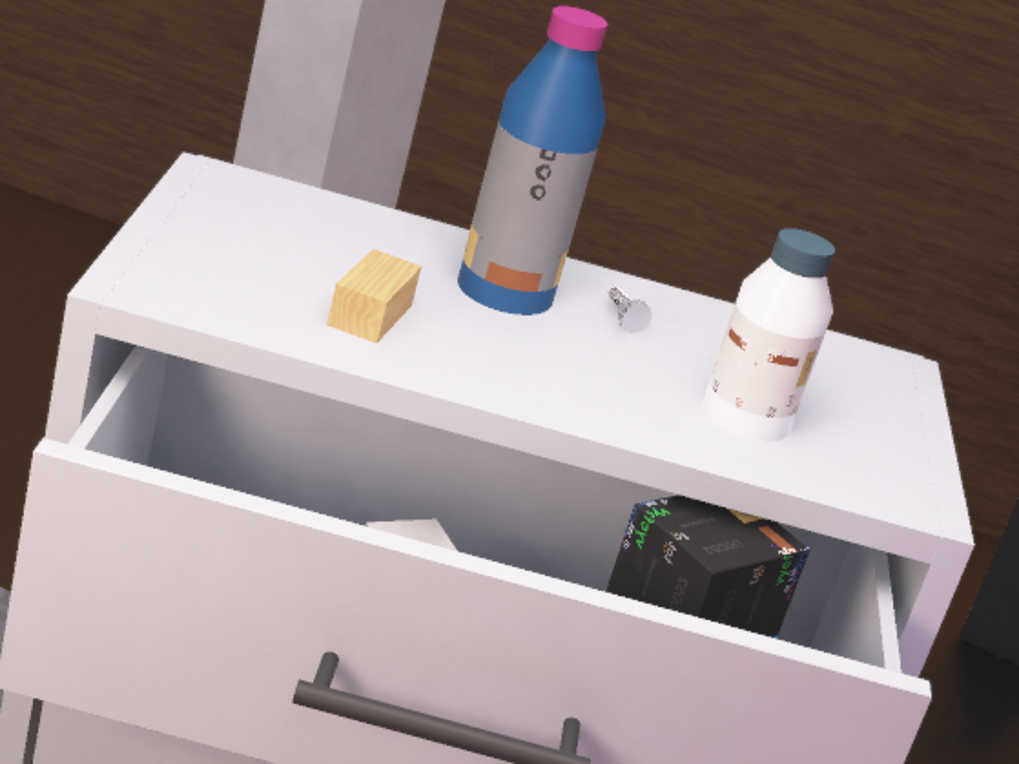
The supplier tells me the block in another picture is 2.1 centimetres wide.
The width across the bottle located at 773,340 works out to 4.9 centimetres.
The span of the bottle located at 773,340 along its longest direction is 11.2 centimetres.
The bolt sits 106 centimetres from the camera.
